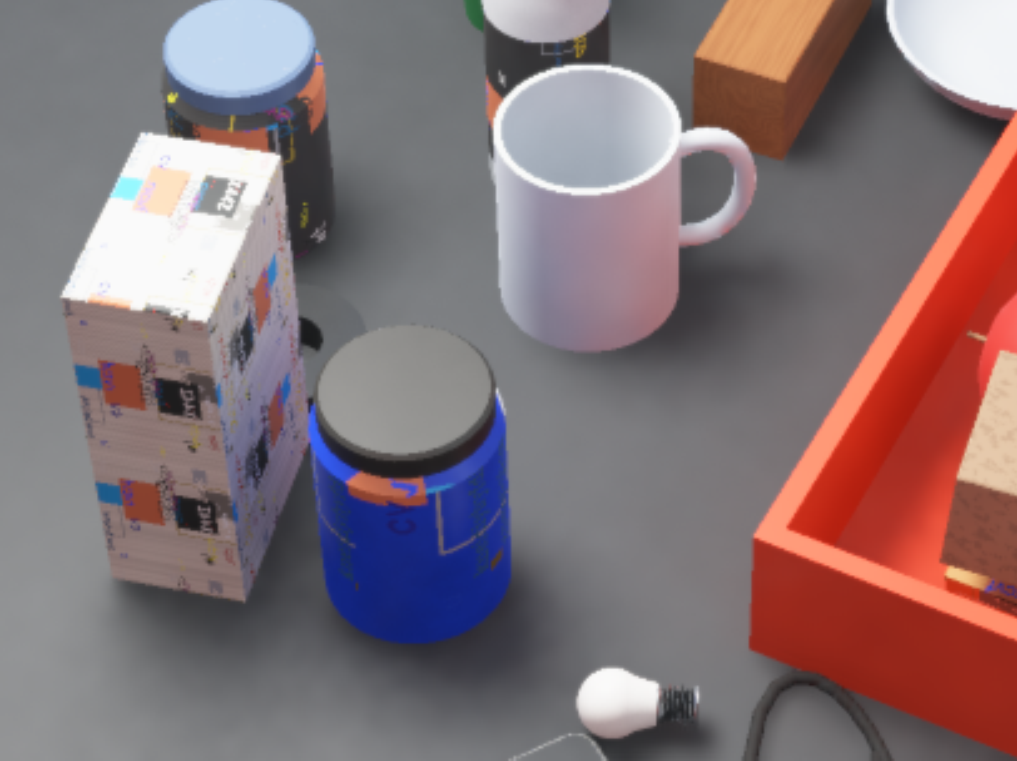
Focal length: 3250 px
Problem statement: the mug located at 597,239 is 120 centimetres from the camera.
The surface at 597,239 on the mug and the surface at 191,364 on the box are 19 centimetres apart.
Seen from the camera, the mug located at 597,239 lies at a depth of 120 centimetres.
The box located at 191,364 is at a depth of 107 centimetres.
